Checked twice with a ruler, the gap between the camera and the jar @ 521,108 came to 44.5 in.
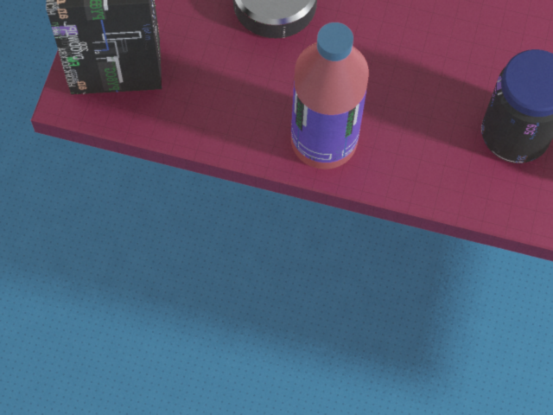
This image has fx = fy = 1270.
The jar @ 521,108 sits 44.5 in from the camera.
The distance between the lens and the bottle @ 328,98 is 43.1 in.
